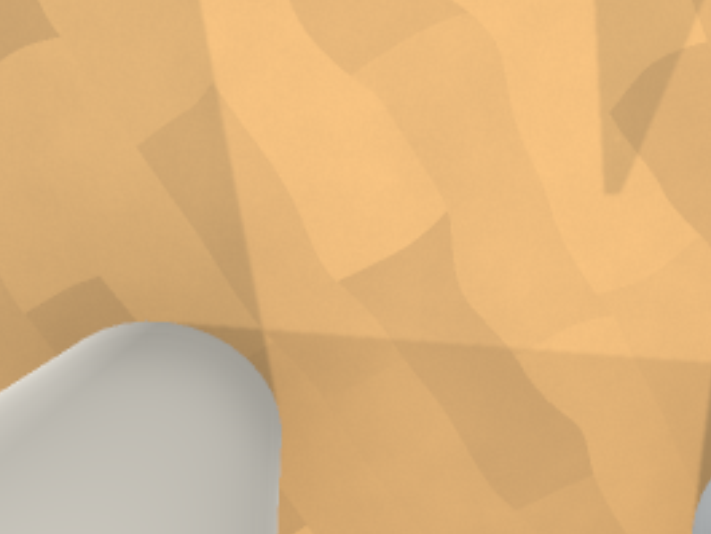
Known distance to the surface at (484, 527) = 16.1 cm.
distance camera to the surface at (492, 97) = 13.5 cm.
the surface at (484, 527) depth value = 16.1 cm.
